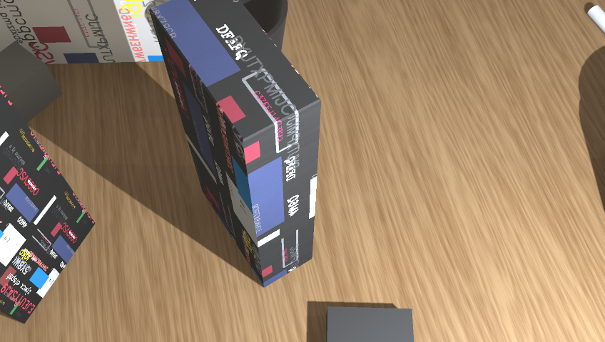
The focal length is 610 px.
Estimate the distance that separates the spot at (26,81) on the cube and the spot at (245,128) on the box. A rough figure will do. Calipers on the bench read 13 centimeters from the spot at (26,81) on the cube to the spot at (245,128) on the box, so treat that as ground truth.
13 centimeters
